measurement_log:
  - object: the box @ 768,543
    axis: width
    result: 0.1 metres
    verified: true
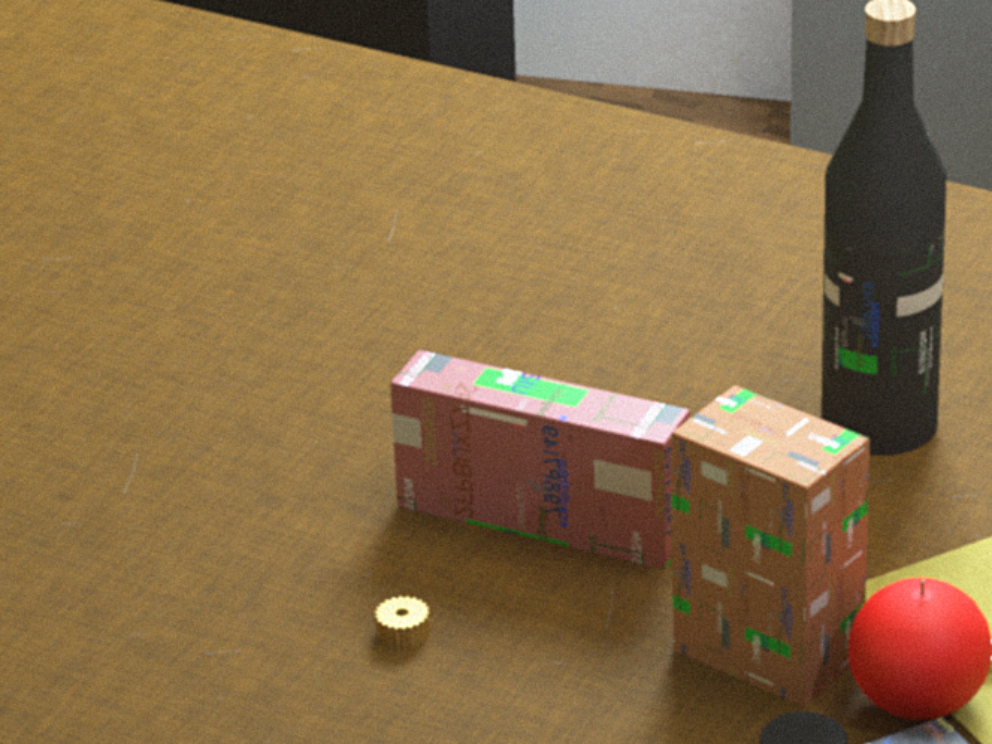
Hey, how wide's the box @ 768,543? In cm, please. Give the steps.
Physical size ≈ 10.0 cm, as given
No estimate is needed, so the answer is 10.0 cm.
